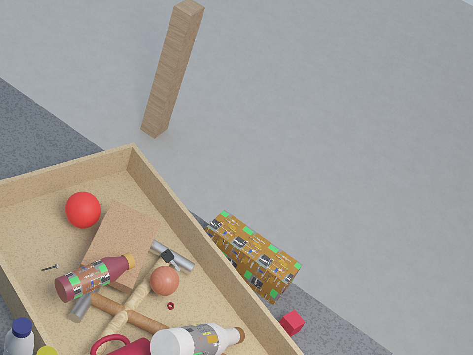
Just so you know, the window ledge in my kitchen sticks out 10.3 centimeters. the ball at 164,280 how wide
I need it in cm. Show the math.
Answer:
Distance from the camera ≈ 124.9 cm
Opposite edges: (150, 280), (179, 280)
Size in the image = 179 - 150 = 29 px
Focal length ≈ 670 px
Actual size = distance from the camera · size in the image / focal length = 124.9 · 29 / 670 = 5.4 cm
